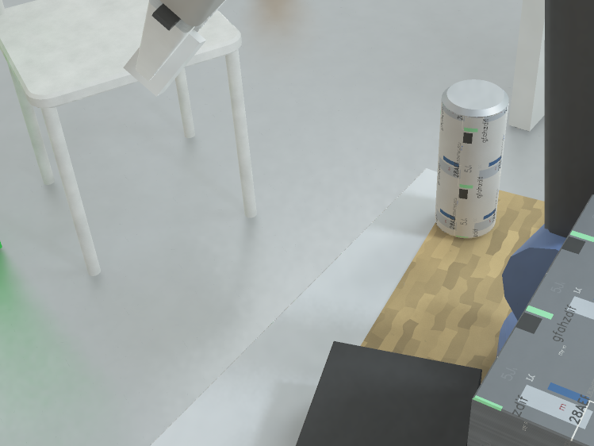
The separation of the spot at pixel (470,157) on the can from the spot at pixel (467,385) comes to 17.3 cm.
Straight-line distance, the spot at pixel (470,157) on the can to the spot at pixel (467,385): 17.3 cm.
